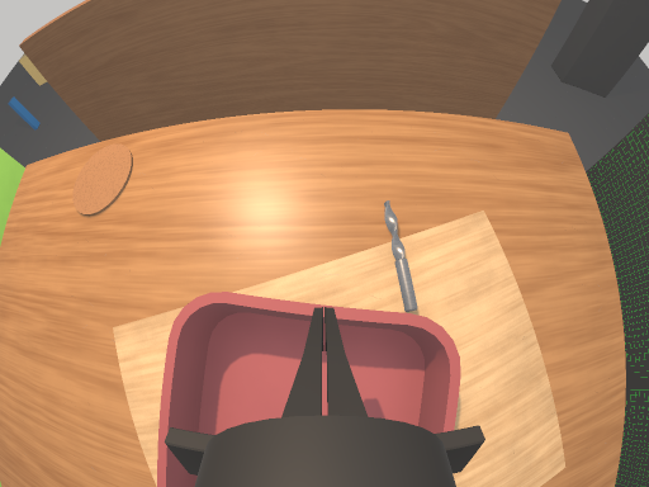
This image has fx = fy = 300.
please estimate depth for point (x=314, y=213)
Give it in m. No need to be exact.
~0.26 metres
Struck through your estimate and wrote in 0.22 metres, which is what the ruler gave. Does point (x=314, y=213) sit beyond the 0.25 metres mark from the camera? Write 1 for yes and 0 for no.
0
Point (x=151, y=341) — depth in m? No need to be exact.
~0.19 metres
